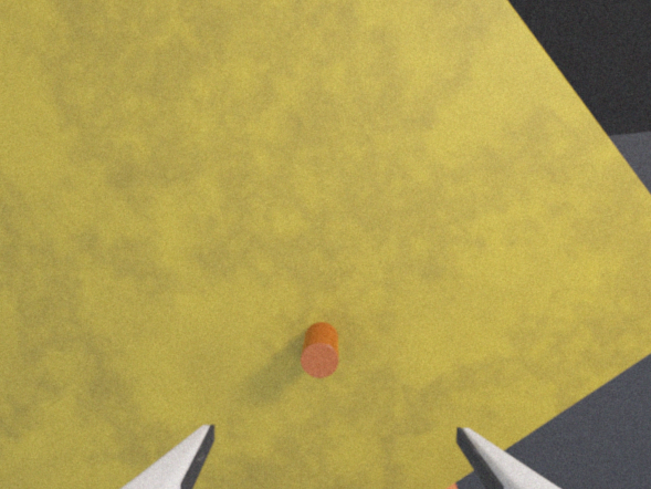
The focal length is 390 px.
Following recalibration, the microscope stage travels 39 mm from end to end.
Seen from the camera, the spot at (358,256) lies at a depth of 313 mm.
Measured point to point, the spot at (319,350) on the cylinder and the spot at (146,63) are 247 mm apart.
